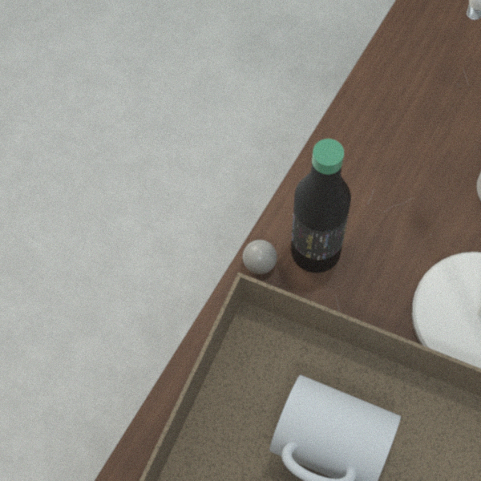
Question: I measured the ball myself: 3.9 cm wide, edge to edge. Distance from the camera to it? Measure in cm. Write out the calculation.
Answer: Actual size: about 3.9 cm, as given
Opposite edges: (243, 256), (276, 256)
Apparent size = 276 - 243 = 33 px
Focal length: about 930 px
Depth = focal length * actual size / apparent size = 930 * 3.9 / 33 = 109.9 cm
